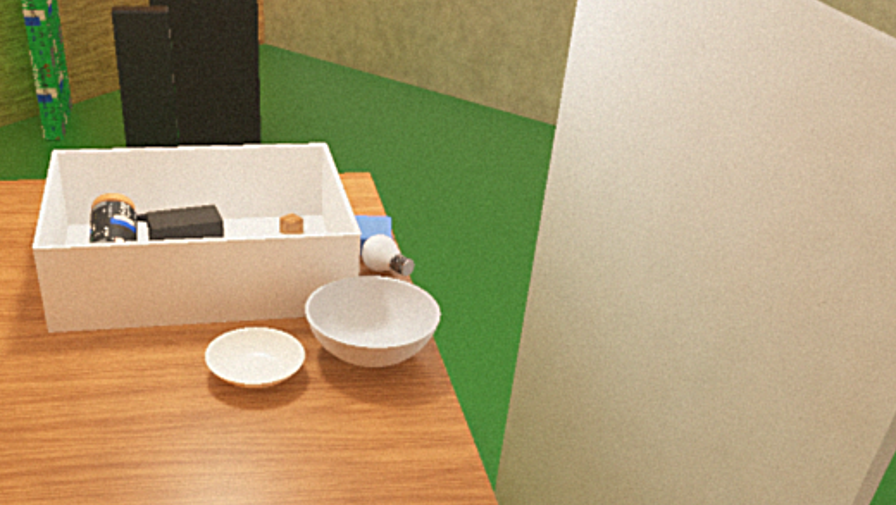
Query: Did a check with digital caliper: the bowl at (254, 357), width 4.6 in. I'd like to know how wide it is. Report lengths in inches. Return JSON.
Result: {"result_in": 4.6}
